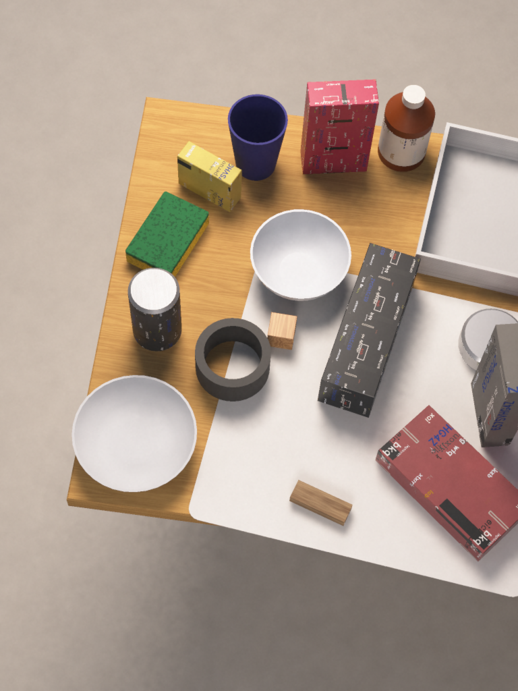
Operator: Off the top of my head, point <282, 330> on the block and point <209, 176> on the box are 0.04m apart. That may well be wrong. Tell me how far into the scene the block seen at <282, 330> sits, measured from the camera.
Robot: 1.83m
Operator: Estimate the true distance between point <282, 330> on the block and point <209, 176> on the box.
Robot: 0.24m
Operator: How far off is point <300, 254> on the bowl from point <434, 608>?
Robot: 0.86m
